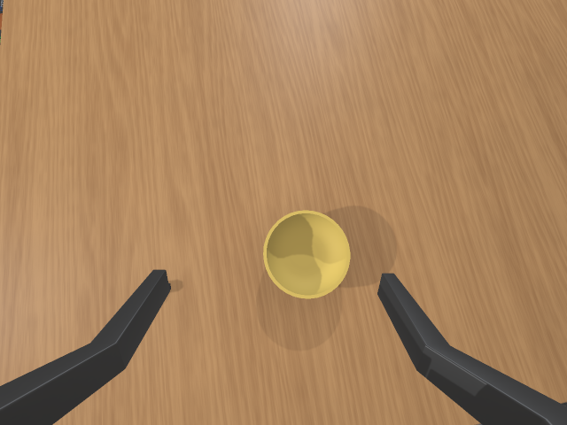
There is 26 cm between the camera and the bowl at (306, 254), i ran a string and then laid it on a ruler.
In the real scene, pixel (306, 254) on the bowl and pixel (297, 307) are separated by 5.4 cm, point to point.
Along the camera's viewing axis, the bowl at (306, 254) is 26 cm out.
